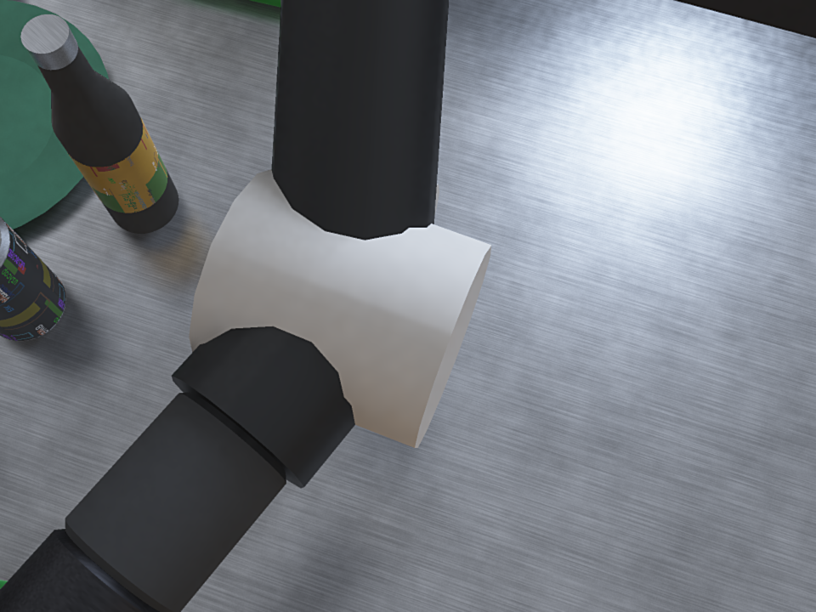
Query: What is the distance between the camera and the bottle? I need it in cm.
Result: roughly 62.8 cm
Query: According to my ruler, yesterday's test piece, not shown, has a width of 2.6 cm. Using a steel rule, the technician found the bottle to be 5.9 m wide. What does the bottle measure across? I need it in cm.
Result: I think there's been a mix-up: it looks like 5.9 cm, not 5.9 m.
